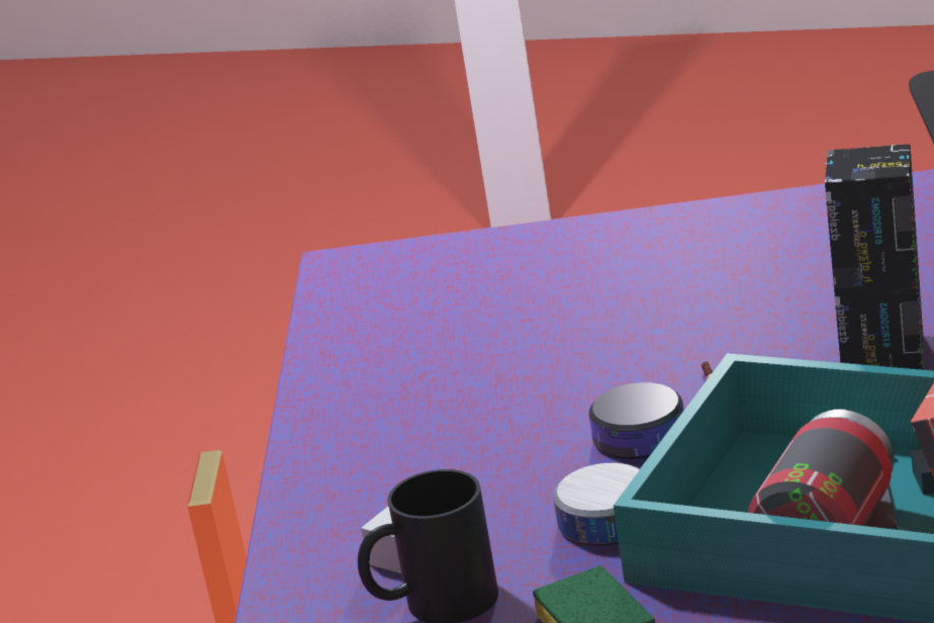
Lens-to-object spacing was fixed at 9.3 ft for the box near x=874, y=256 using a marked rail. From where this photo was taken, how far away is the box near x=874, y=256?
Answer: 9.3 ft
